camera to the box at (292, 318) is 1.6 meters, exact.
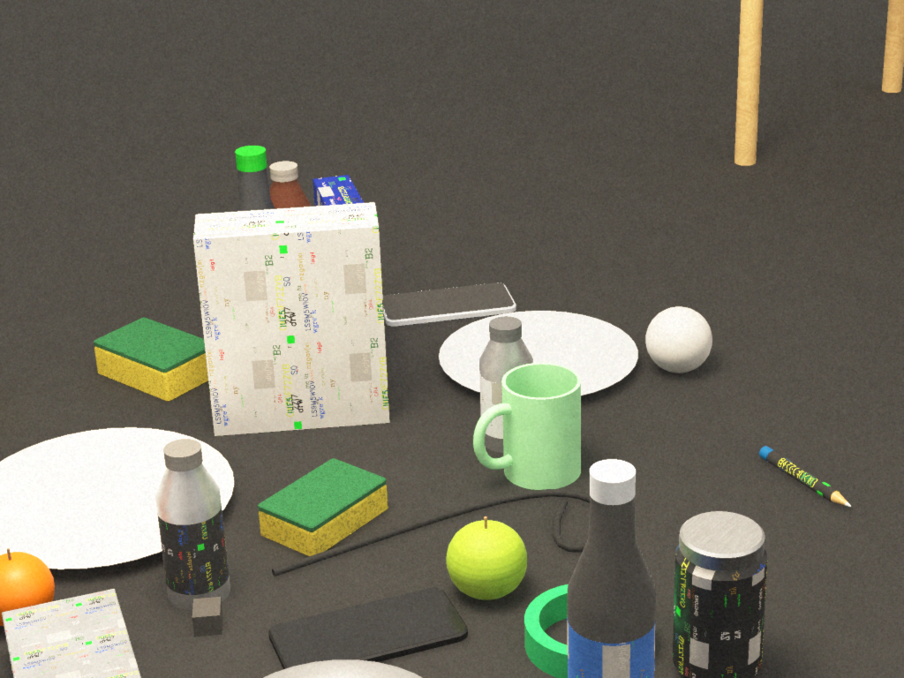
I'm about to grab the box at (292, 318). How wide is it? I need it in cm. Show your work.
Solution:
Depth ≈ 160.0 cm (given)
Opposite edges: (203, 325), (382, 311)
Span in pixels = √((382 − 203)² + (325 − 311)²) = 180 px
Focal length ≈ 1730 px
Physical span = depth × span in pixels ÷ focal length = 160.0 × 180 ÷ 1730 = 16.6 cm
